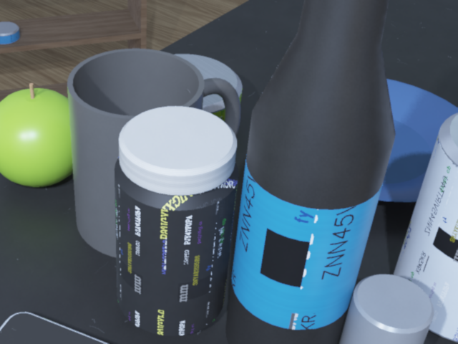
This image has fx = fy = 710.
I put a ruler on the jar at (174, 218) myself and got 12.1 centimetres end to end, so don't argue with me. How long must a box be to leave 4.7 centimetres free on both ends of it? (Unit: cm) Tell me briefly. Going by the figure you gave, it's 21.5 centimetres.
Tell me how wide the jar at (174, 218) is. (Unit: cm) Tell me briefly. 5.8 centimetres
